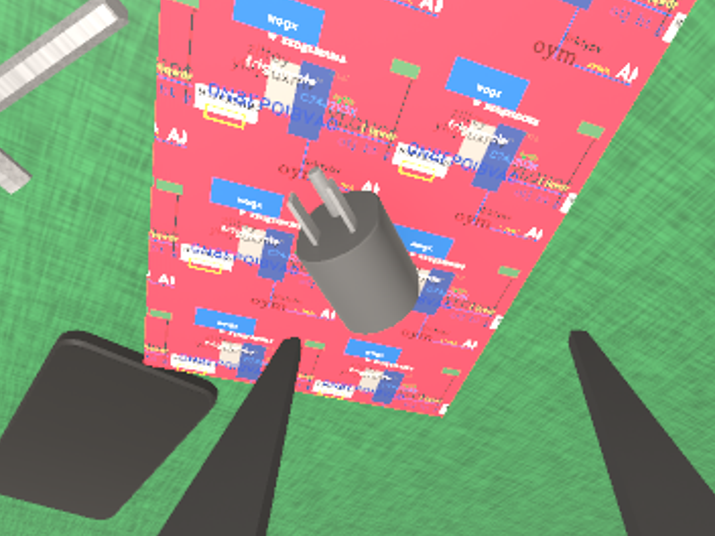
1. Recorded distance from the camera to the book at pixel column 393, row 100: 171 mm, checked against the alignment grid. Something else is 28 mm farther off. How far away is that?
199 mm
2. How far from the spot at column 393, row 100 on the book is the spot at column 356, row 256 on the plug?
~49 mm
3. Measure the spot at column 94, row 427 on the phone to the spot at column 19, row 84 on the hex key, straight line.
~175 mm
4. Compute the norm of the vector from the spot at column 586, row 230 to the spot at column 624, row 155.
~33 mm
